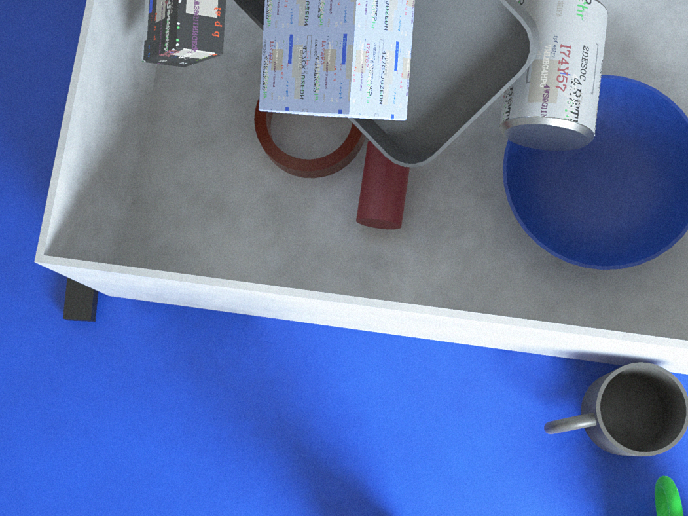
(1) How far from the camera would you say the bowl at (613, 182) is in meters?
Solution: around 0.898 metres
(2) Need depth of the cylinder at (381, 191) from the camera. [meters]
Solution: around 0.88 metres
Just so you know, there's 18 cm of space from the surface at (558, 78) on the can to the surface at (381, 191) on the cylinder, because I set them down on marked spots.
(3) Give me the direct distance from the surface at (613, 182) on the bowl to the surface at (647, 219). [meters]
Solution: around 0.045 metres
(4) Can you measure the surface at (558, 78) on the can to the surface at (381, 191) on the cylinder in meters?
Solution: 0.18 metres
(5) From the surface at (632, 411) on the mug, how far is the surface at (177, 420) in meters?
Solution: around 0.389 metres
